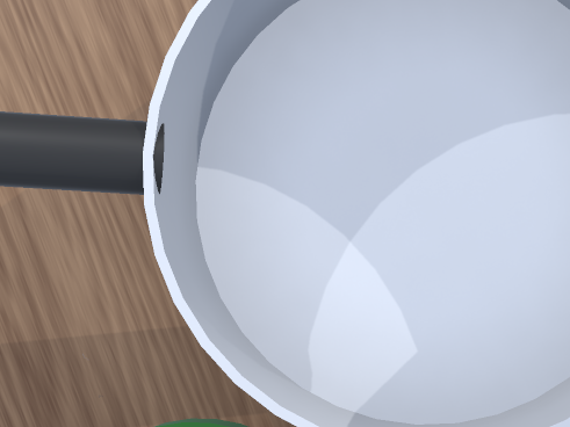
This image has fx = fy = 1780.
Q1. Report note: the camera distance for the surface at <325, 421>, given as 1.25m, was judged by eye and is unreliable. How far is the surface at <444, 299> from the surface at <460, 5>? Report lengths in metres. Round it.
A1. Approx. 0.1m

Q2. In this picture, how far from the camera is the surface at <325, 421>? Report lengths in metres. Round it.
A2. Approx. 0.54m

